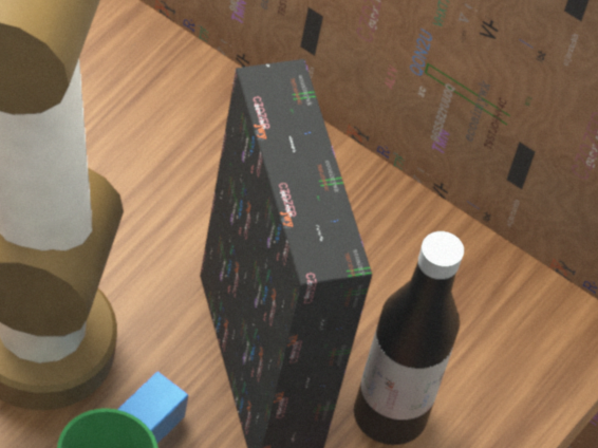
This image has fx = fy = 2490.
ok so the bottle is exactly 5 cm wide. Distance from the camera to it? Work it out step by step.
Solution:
Physical size = 5.0 cm (your figure)
Opposite edges: (377, 325), (451, 350)
Apparent size = √((451 - 377)² + (350 - 325)²) = 78 px
Depth = focal length × physical size / apparent size = 2490 × 5.0 / 78 = 159.6 cm
